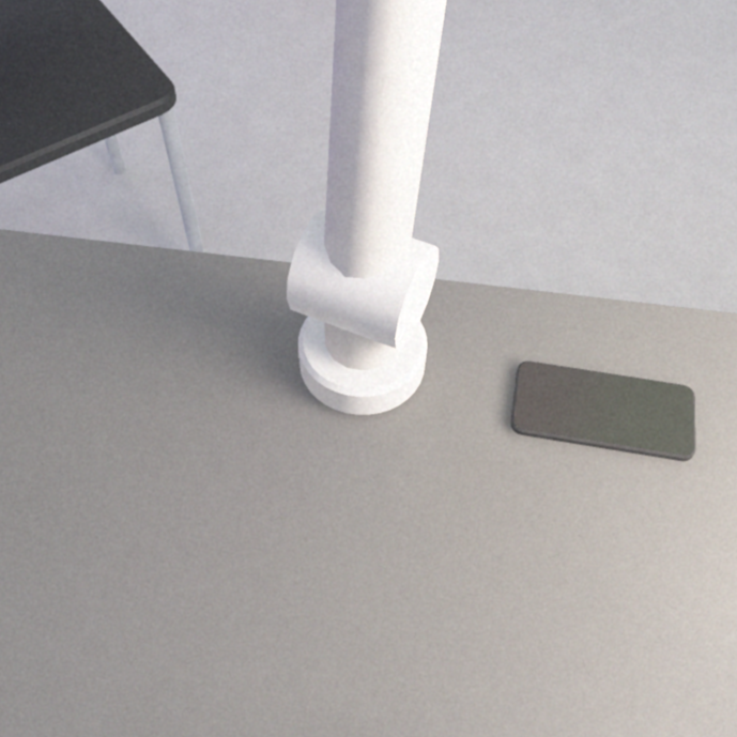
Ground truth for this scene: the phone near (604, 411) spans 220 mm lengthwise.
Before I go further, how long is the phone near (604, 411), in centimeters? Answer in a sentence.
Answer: It's 22 cm.
